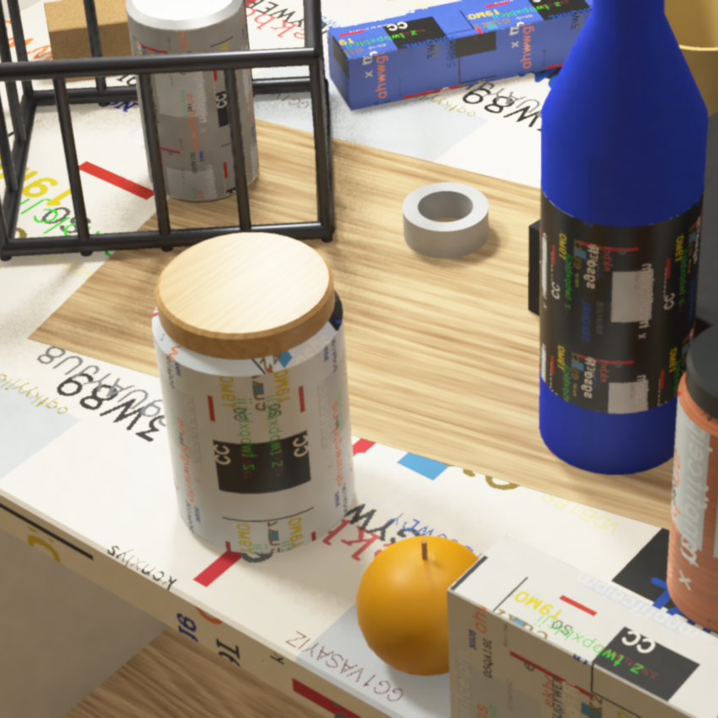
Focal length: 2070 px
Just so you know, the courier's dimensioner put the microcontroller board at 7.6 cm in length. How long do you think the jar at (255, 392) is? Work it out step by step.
Distance from the camera ≈ 96.5 cm
Edge pixels: (235, 234), (280, 551)
Size in pixels = sqrt((280 - 235)^2 + (551 - 234)^2) = 320 px
Physical size = distance from the camera * size in pixels / focal length = 96.5 * 320 / 2070 = 14.9 cm
